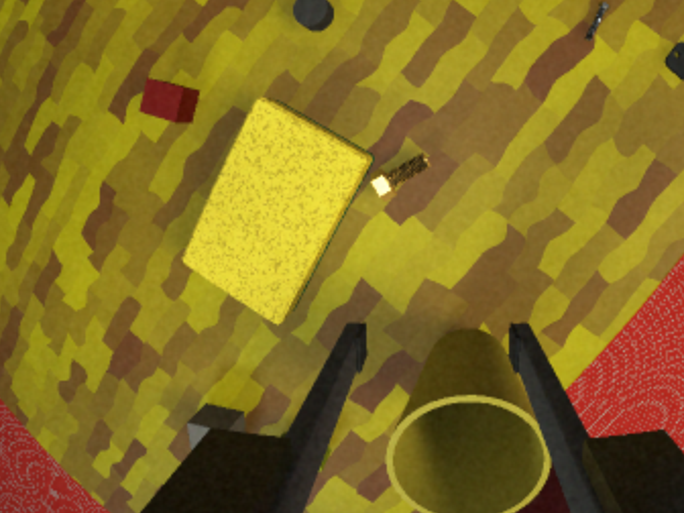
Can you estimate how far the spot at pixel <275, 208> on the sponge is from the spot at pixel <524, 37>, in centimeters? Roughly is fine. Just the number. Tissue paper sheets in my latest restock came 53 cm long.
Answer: 17
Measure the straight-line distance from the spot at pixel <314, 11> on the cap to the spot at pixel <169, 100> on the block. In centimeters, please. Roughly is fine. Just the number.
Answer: 10
